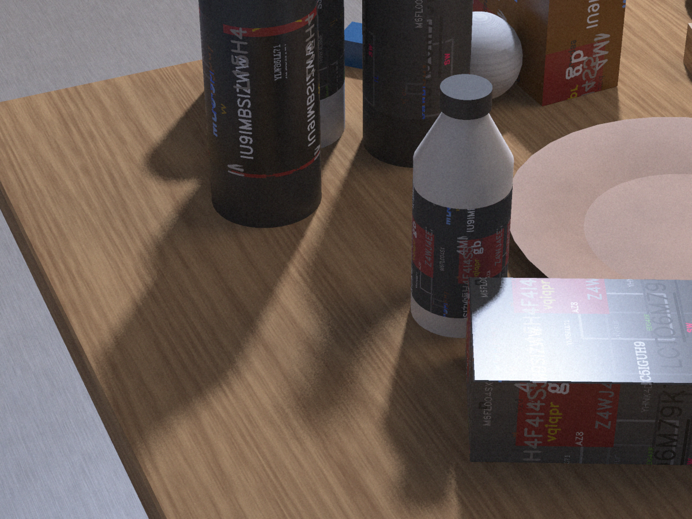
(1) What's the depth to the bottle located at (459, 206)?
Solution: Estimated at 96 cm.
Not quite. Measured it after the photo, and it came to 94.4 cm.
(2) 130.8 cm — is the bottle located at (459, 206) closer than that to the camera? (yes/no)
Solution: Yes
